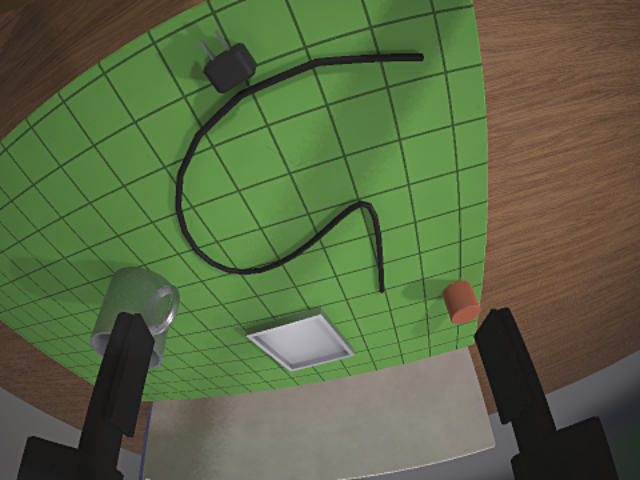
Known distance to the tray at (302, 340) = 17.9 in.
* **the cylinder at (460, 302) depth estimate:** 14.8 in.
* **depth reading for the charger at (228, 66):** 7.4 in.
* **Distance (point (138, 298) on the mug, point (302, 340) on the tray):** 8.9 in.
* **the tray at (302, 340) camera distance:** 17.9 in.
